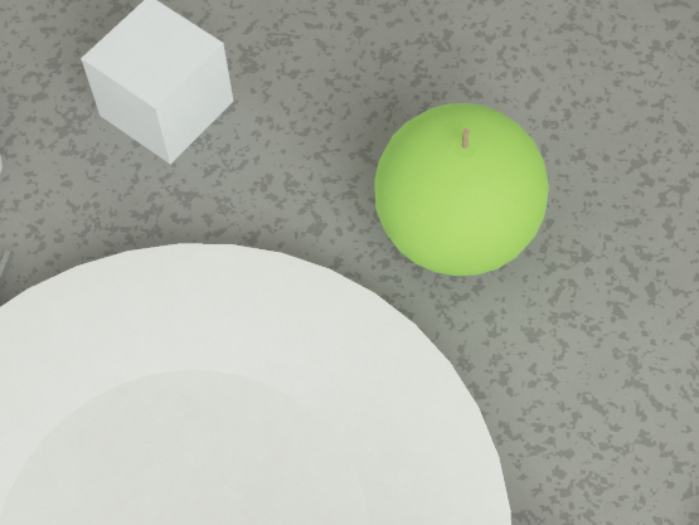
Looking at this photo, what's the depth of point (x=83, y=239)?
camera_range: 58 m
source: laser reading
That 58 m doesn't fit this picture. I'd estimate 57.6 centimetres.
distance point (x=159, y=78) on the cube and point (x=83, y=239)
It comes to 7.7 centimetres.
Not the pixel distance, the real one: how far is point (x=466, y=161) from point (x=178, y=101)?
Roughly 13.2 centimetres.
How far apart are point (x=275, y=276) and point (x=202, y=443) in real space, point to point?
approx 7.4 centimetres
